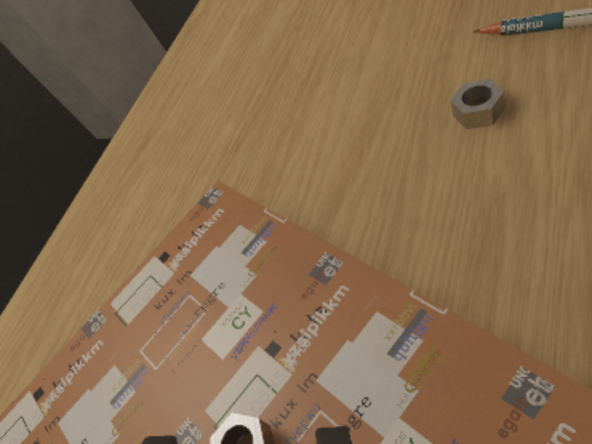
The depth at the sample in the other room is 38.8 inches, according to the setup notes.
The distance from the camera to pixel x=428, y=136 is 9 inches.
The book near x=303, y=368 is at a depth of 5.9 inches.
